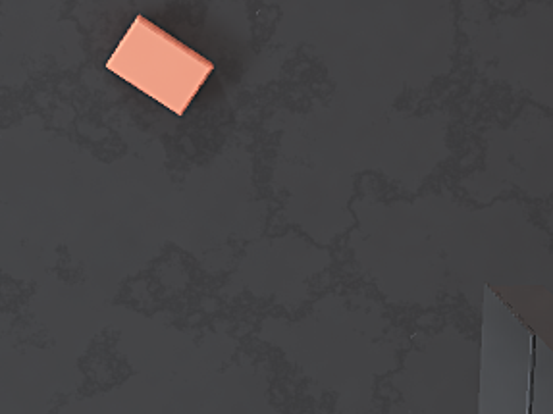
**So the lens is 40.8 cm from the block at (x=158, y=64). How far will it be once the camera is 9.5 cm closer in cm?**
It works out to 31.3 cm.

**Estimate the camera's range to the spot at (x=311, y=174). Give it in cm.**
The depth is 44.4 cm.

